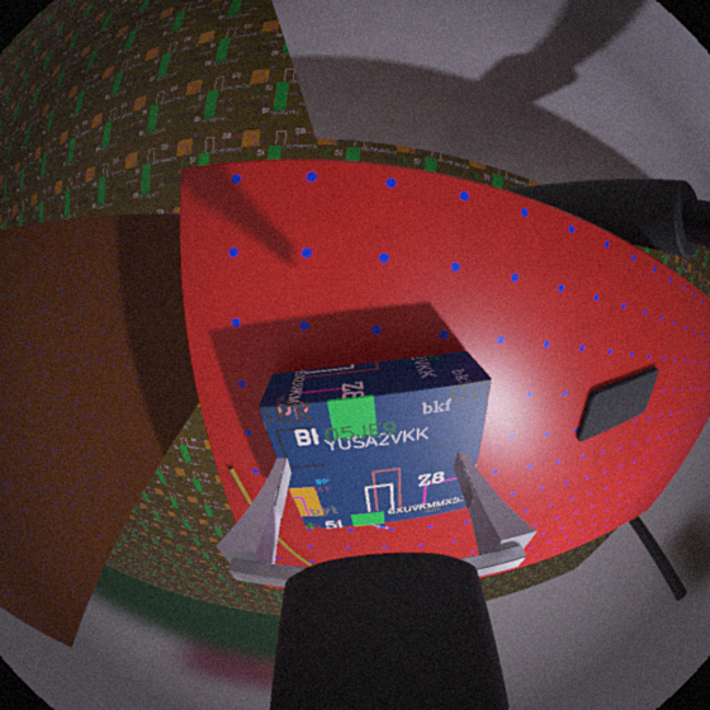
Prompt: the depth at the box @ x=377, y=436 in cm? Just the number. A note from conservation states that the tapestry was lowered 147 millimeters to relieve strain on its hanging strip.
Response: 18.1

